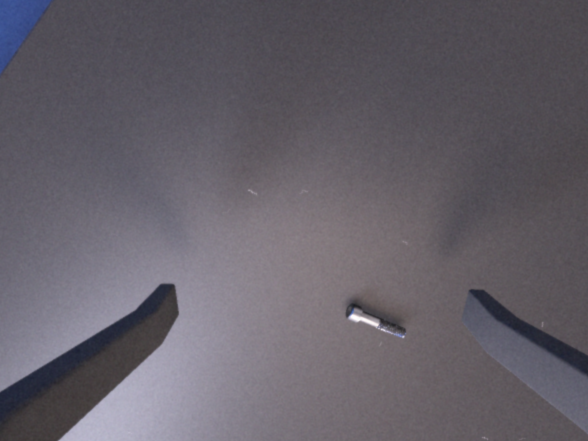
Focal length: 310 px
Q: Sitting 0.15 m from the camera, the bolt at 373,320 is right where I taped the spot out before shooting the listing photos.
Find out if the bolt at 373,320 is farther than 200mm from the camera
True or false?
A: False.
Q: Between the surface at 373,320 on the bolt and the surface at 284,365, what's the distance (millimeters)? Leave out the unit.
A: 57
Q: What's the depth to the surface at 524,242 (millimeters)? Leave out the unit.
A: 141
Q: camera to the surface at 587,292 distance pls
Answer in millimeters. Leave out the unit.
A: 150
